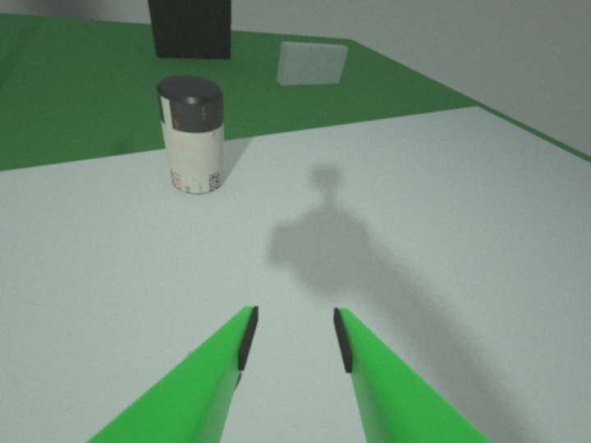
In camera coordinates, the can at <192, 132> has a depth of 284 mm.
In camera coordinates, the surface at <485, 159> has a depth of 589 mm.
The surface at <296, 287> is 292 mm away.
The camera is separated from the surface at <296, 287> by 292 mm.
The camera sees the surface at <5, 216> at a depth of 286 mm.
